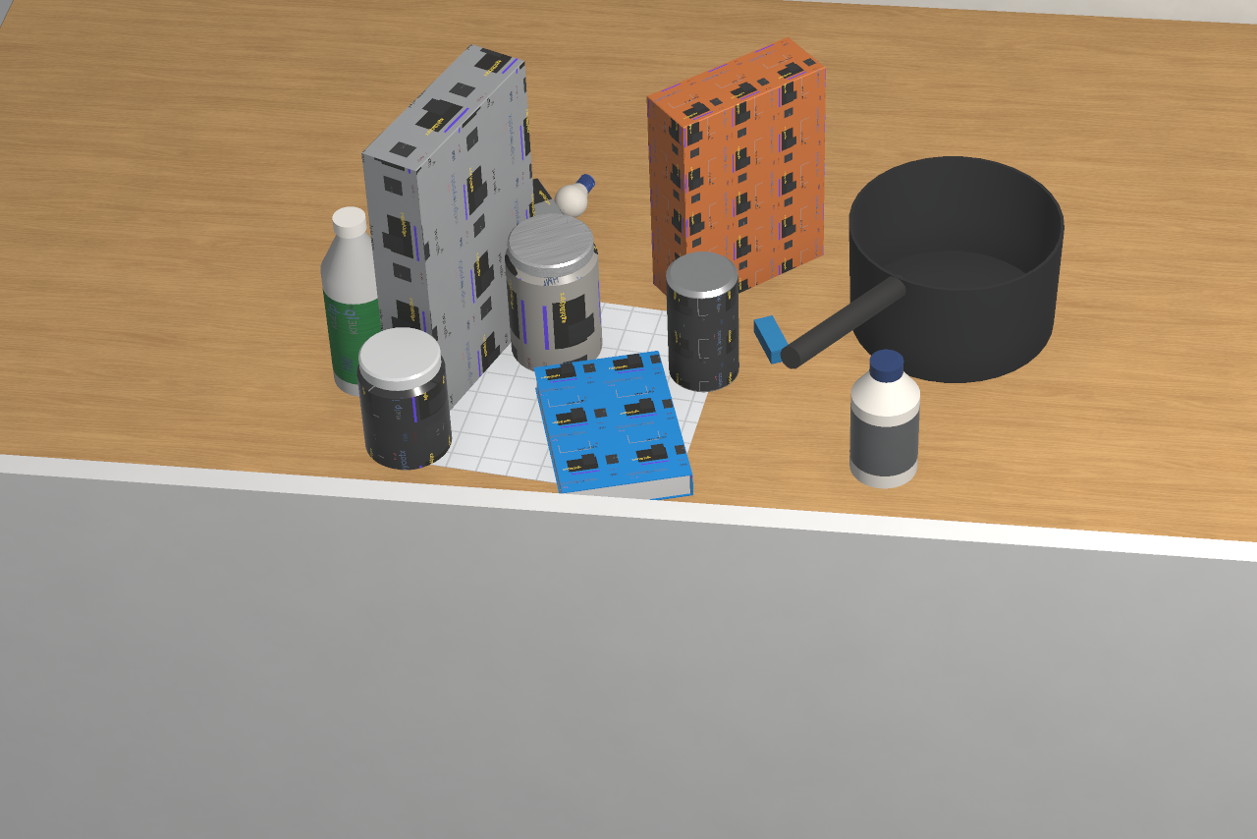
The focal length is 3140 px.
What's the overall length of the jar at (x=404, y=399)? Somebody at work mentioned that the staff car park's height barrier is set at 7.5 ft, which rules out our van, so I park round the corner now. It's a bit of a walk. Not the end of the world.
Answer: Around 0.4 ft.
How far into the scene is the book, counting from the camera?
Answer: Around 9.4 ft.
